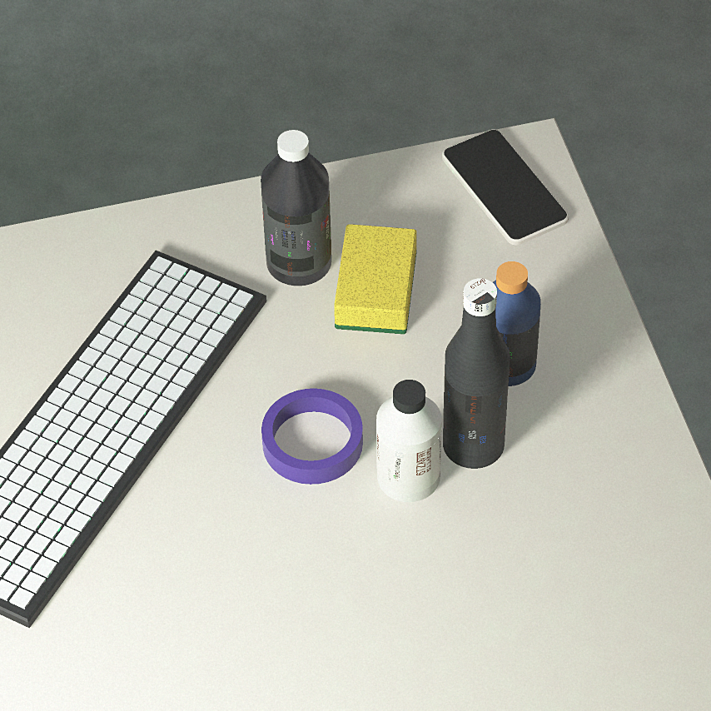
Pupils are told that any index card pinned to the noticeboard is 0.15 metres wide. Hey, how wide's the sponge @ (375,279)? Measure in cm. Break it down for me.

Depth ≈ 233.9 cm
Opposite edges: (339, 274), (412, 283)
Size in pixels = √((412 - 339)² + (283 - 274)²) = 74 px
Focal length ≈ 2330 px
True size = depth · size in pixels / focal length = 233.9 · 74 / 2330 = 7.4 cm
